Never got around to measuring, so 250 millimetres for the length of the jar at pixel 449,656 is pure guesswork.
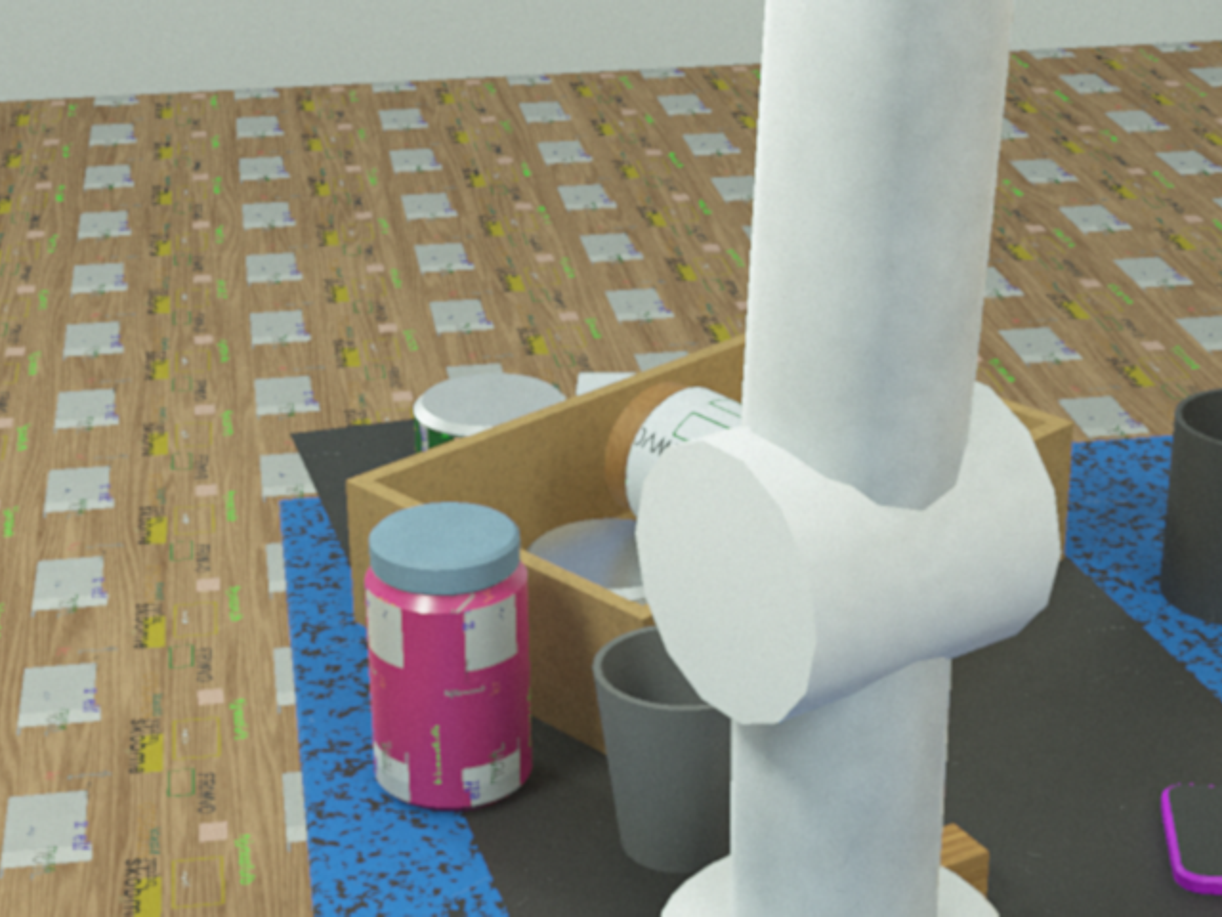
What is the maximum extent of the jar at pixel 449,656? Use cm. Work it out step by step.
Depth ≈ 103.4 cm
Edge pixels: (441, 503), (457, 810)
Span in the image = √((457 - 441)² + (810 - 503)²) = 307 px
Focal length ≈ 2470 px
Physical span = depth × span in the image / focal length = 103.4 × 307 / 2470 = 12.9 cm
